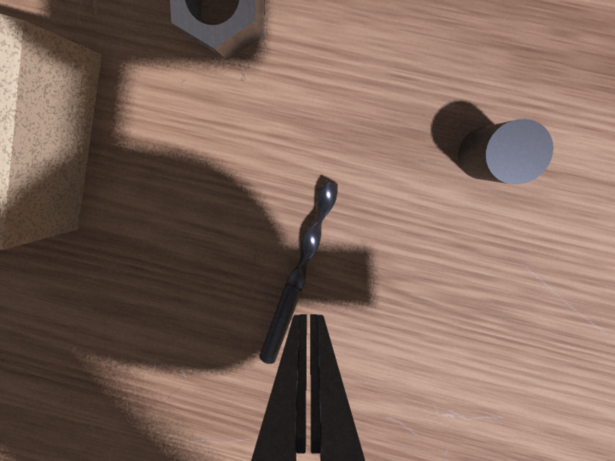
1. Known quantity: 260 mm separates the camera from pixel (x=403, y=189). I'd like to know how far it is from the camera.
The camera depth at pixel (x=403, y=189) is 260 mm.
